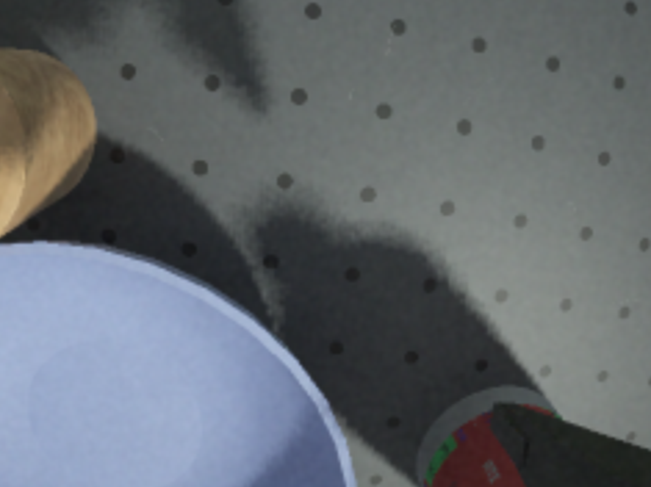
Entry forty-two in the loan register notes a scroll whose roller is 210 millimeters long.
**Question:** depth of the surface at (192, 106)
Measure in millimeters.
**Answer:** Looks like 200 millimeters.

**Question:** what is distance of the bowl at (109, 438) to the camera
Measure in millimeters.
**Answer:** I'd estimate 227 millimeters.

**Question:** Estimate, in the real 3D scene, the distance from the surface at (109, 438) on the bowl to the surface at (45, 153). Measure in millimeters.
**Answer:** That's roughly 127 millimeters.

